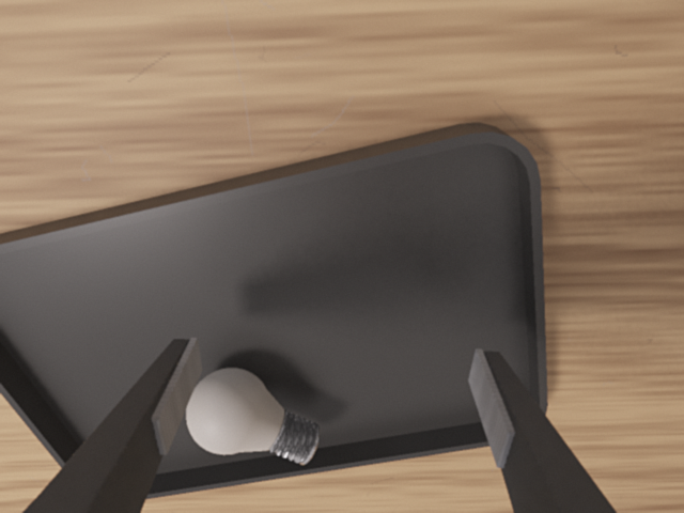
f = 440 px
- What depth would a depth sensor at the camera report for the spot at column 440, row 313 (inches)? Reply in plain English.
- The z-distance from the camera to the spot at column 440, row 313 is 5.5 inches.
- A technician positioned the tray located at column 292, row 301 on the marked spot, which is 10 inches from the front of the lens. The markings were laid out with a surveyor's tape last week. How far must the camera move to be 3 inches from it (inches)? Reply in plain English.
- Going by the figure you gave, it's 7 inches.
